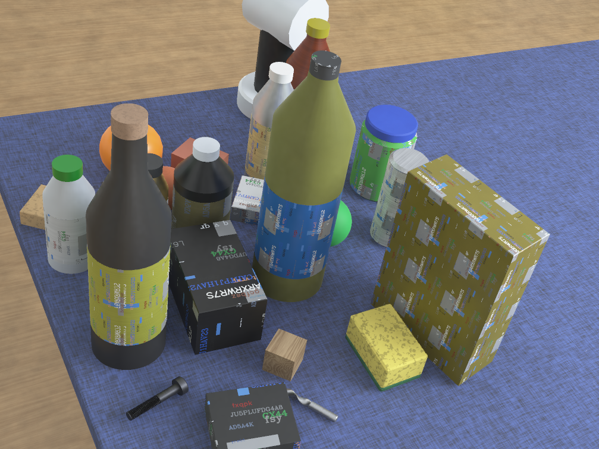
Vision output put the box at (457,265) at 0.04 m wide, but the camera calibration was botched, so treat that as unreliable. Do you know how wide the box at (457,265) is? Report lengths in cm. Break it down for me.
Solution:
Depth: about 90.6 cm
Edge pixels: (388, 241), (519, 300)
Apparent span = sqrt((519 - 388)^2 + (300 - 241)^2) = 144 px
Focal length: about 810 px
Physical span = depth * apparent span / focal length = 90.6 * 144 / 810 = 16.1 cm
